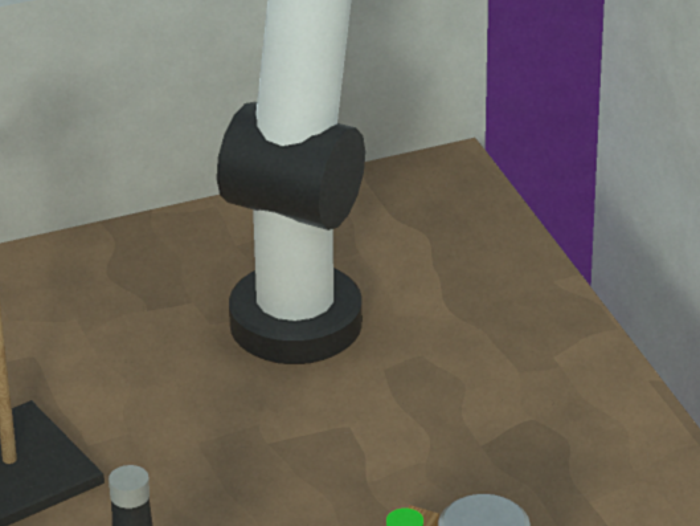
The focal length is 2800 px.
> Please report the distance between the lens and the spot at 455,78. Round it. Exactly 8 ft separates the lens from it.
The spot at 455,78 has a depth from the camera of 8 ft.
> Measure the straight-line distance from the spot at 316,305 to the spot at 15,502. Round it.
The 3D distance between the spot at 316,305 and the spot at 15,502 comes to 1 ft.
